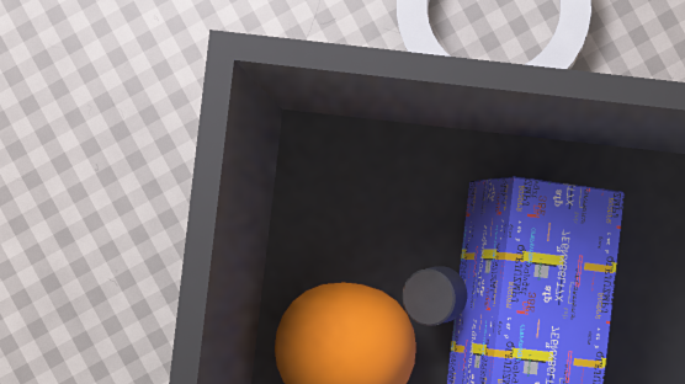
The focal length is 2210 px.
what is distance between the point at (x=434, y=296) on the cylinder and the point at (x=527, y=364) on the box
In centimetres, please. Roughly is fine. Approx. 7cm.
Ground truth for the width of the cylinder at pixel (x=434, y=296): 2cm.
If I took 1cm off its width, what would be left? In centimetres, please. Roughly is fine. 1cm.
